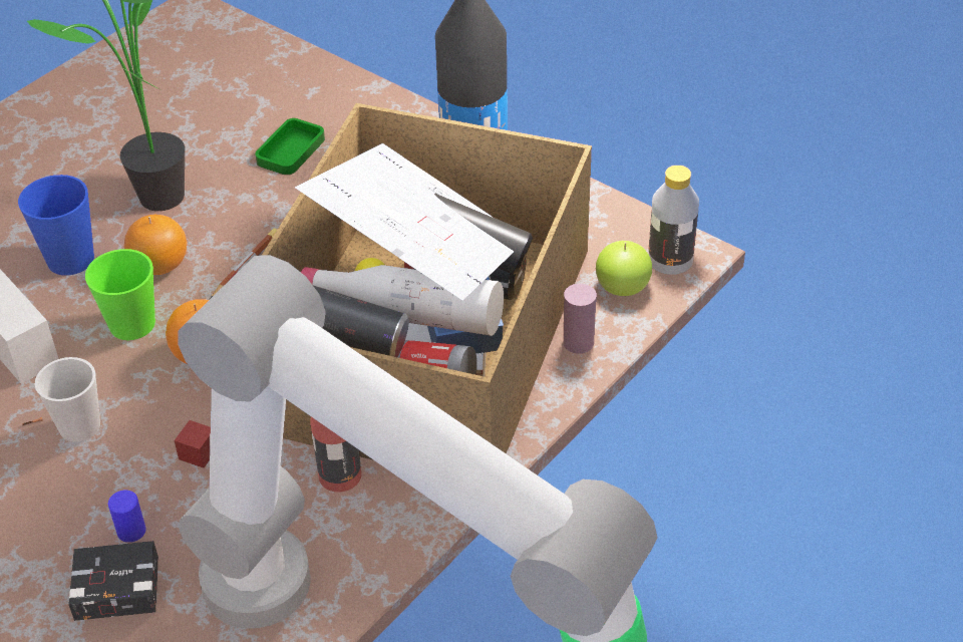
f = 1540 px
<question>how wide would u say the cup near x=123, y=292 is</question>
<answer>Approx. 0.07 metres</answer>
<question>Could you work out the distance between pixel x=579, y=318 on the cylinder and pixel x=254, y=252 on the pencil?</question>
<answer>Approx. 0.44 metres</answer>
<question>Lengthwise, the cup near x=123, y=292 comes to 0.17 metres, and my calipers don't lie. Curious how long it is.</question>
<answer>0.17 metres</answer>
